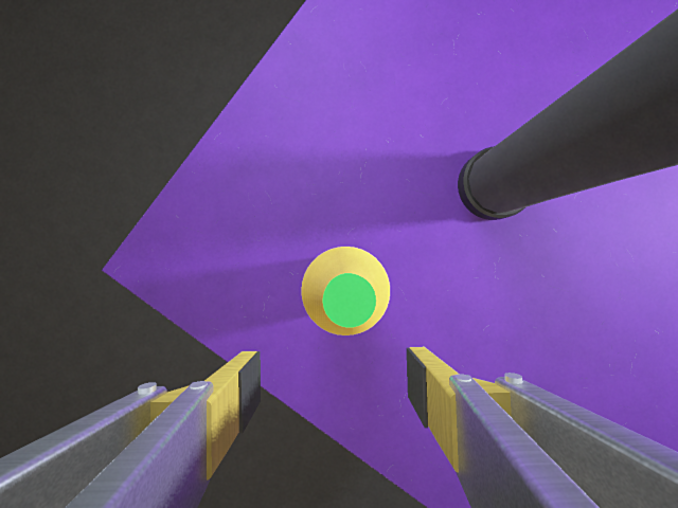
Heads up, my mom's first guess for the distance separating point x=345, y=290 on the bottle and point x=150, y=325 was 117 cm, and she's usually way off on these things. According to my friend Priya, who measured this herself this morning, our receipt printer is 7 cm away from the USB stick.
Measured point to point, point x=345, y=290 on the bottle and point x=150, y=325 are 130 cm apart.
